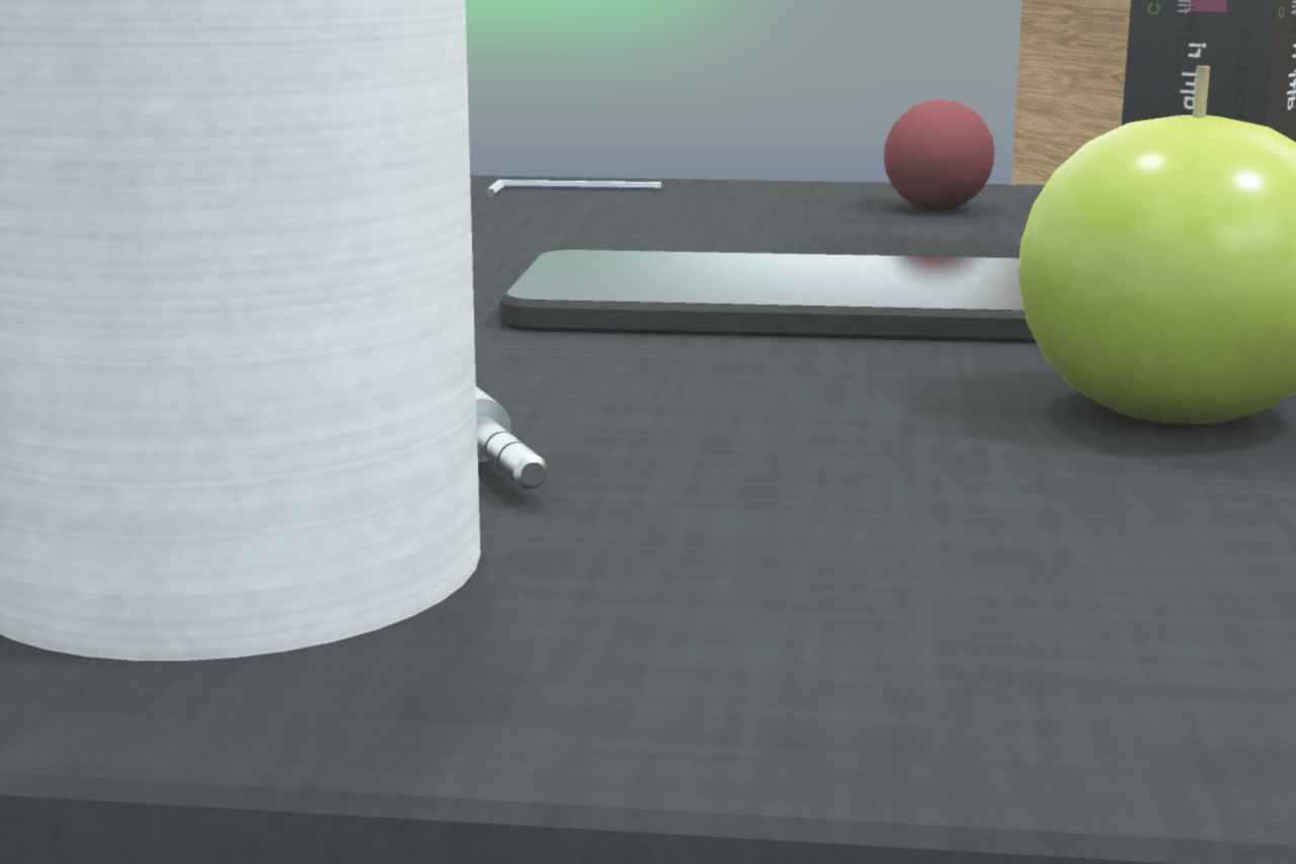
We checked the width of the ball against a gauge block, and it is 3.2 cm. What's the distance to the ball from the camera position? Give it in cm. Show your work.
Real size = 3.2 cm (given)
Endpoints: (884, 154), (993, 154)
Size in pixels = 993 - 884 = 109 px
Focal length: about 1750 px
Distance = focal length * real size / size in pixels = 1750 * 3.2 / 109 = 51.4 cm
